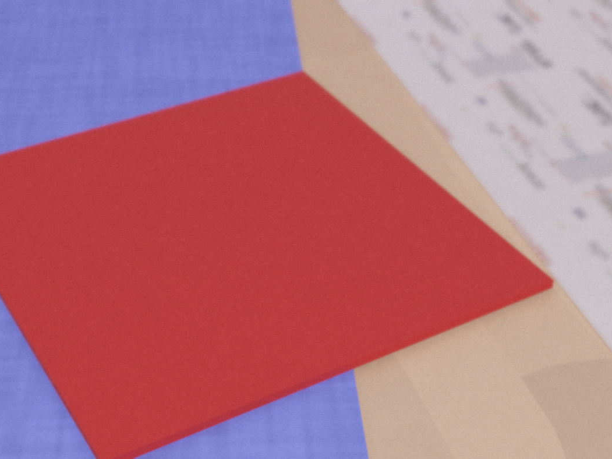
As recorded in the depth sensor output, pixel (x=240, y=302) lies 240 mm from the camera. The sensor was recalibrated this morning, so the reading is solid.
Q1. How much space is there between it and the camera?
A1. 240 mm

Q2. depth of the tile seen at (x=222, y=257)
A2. Approx. 252 mm

